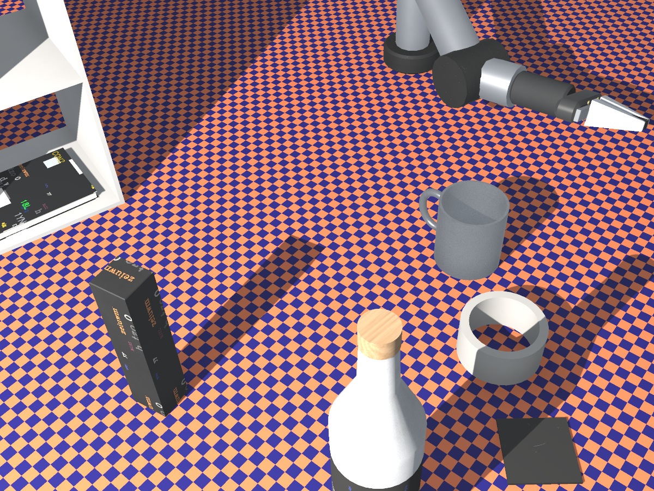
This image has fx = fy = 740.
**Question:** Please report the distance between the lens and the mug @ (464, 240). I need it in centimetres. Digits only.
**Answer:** 87

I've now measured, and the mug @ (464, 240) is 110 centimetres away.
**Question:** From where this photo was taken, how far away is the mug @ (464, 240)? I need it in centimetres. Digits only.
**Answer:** 110

